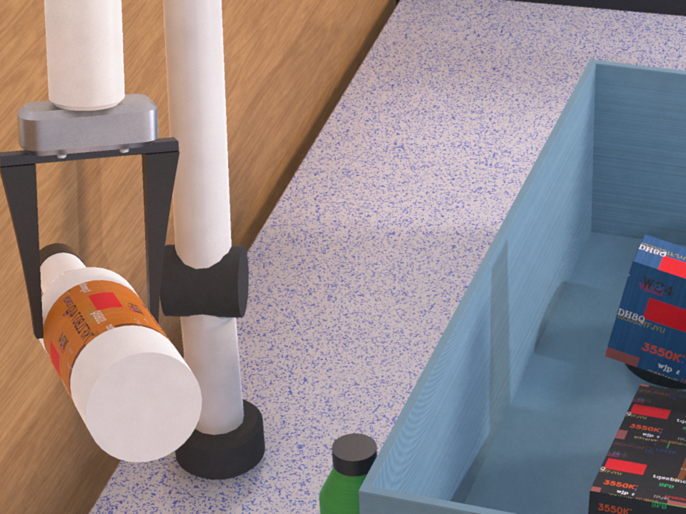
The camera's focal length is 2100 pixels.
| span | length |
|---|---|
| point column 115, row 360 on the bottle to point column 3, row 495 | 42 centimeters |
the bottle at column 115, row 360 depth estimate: 106 centimeters
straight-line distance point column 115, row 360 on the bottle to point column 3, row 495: 42 centimeters
